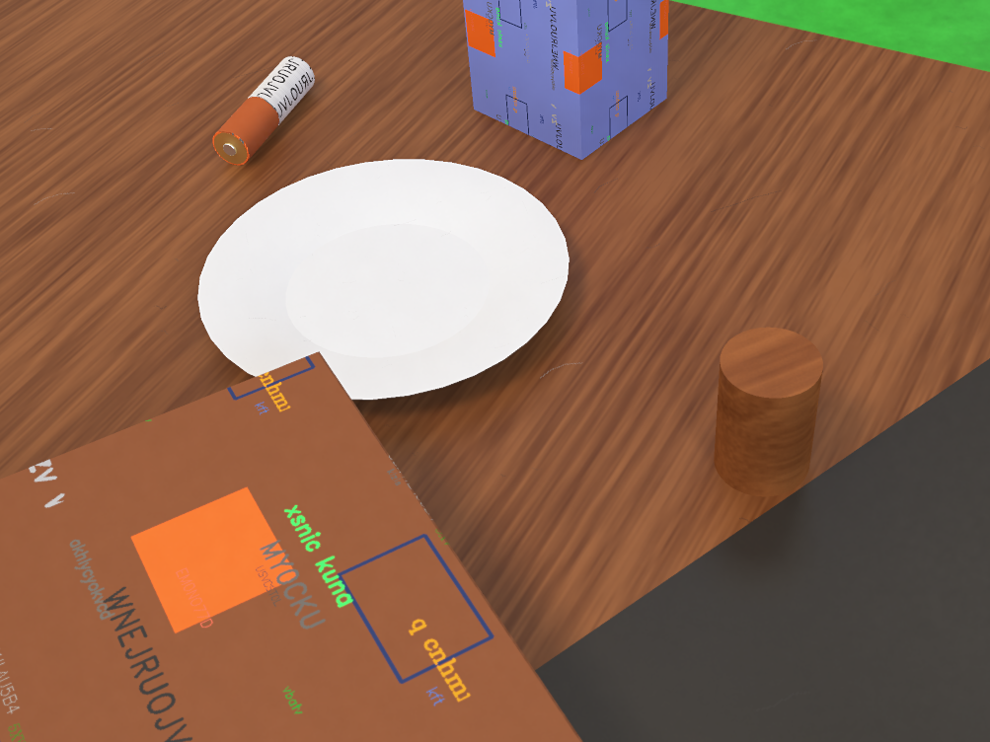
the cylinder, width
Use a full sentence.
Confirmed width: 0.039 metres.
The cylinder measures 0.039 metres across.

